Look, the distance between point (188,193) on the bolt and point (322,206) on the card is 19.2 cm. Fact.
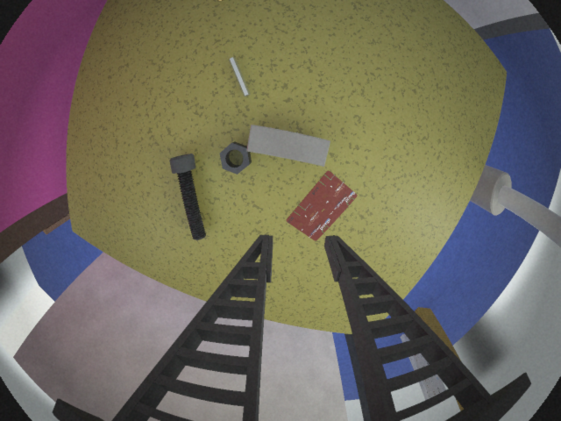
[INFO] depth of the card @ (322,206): 29.4 cm
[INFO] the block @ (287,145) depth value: 22.5 cm
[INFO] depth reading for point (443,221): 30.4 cm
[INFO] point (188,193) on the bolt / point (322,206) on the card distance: 19.2 cm
